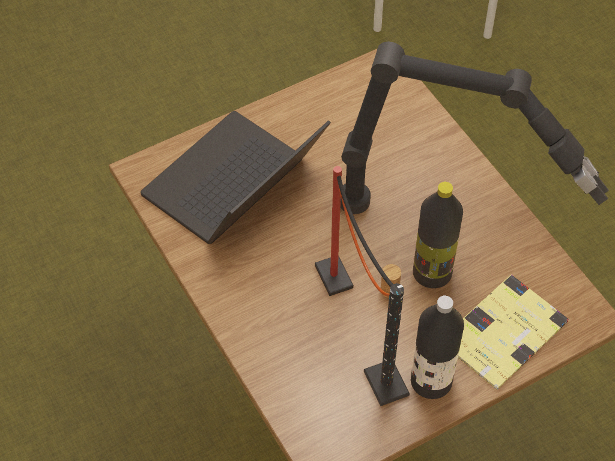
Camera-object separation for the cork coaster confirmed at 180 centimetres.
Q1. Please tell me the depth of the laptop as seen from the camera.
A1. about 288 centimetres

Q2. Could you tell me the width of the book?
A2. about 16 centimetres

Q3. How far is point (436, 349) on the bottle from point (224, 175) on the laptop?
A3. about 75 centimetres

